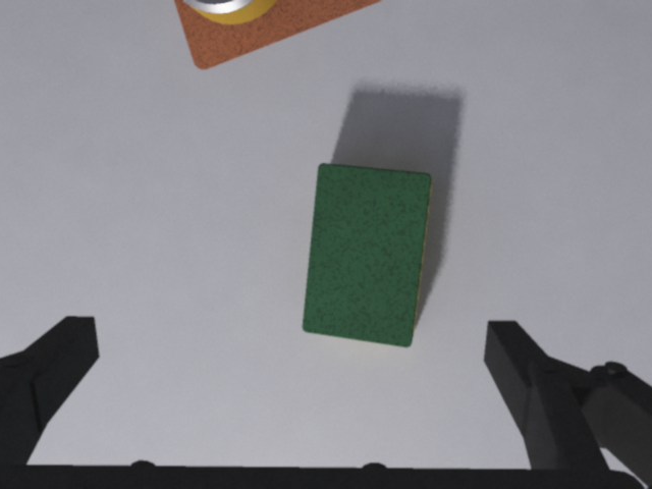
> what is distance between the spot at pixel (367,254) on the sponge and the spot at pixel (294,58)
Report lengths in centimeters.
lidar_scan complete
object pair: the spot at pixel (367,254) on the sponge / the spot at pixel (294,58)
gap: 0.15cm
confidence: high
It looks closer to 15.2cm, so I'd double-check that 0.15cm.
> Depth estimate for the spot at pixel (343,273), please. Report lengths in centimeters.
38.1cm.
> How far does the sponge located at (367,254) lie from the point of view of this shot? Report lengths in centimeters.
37.7cm.
